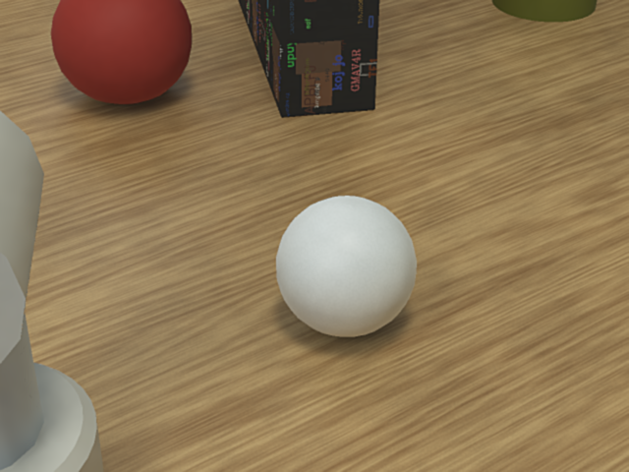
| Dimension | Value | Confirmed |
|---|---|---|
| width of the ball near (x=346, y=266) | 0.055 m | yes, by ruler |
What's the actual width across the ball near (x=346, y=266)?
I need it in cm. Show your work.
True span: about 5.5 cm (your figure)
So the width is 5.5 cm.
